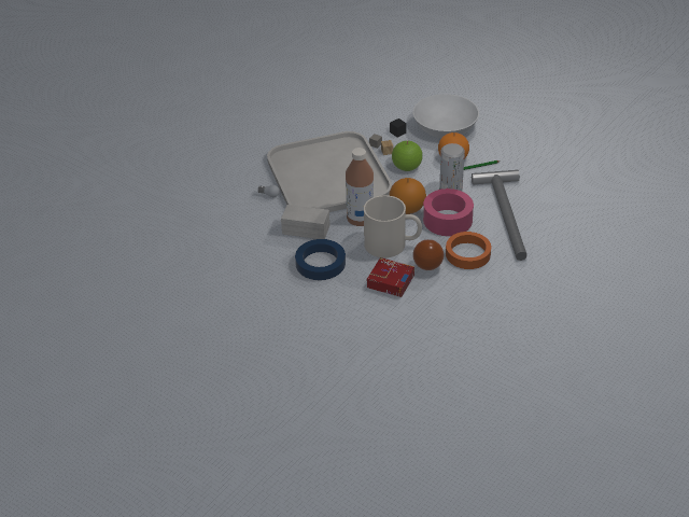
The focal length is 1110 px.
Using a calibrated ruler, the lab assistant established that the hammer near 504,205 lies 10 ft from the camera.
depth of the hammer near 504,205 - 10 ft
